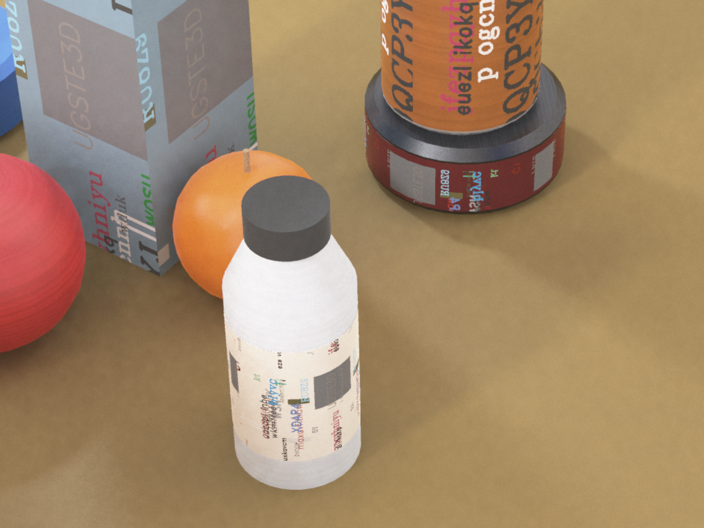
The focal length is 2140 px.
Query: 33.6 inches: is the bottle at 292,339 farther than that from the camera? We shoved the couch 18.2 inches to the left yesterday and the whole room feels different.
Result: no
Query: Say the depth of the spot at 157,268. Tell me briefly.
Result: Maybe 34 inches.
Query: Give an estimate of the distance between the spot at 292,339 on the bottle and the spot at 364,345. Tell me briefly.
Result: About 4.3 inches apart.
